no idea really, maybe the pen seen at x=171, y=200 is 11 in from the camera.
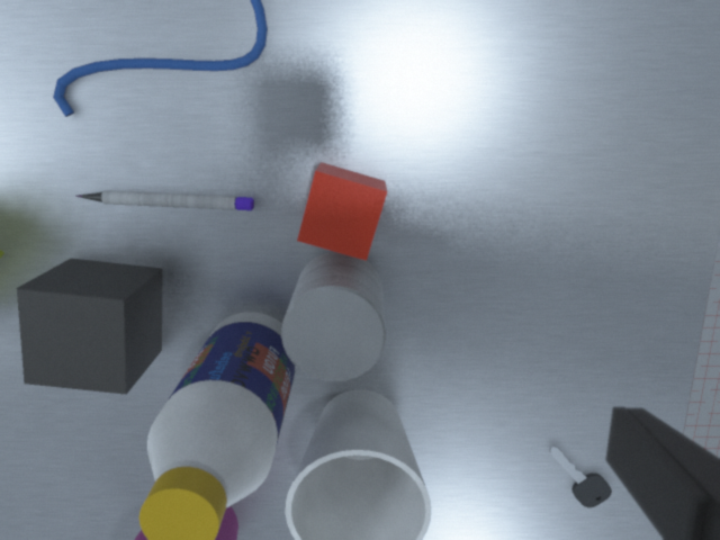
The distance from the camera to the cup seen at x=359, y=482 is 13.6 in.
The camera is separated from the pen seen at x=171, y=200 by 12.1 in.
